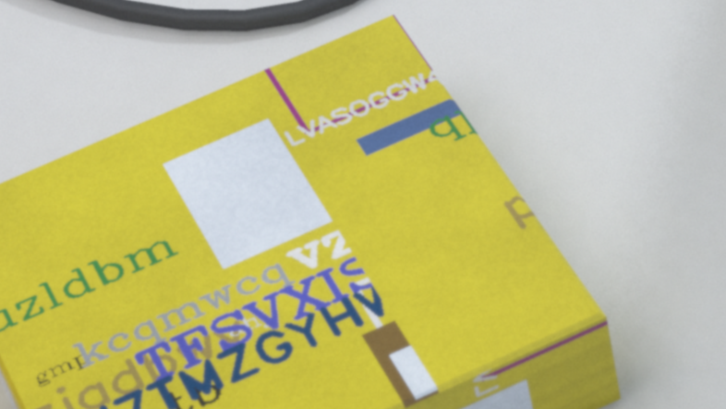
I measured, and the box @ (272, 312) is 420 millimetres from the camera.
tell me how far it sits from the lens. 420 millimetres
